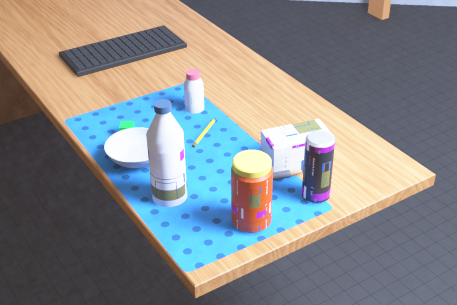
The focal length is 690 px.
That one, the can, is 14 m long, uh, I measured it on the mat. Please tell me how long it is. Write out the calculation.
14 m can't be right, so I'll go by the picture.
Distance from the camera ≈ 126.5 cm
Endpoints: (315, 203), (320, 130)
Apparent span = sqrt((320 - 315)^2 + (203 - 130)^2) = 73 px
True span = distance from the camera * apparent span / focal length = 126.5 * 73 / 690 = 13.4 cm
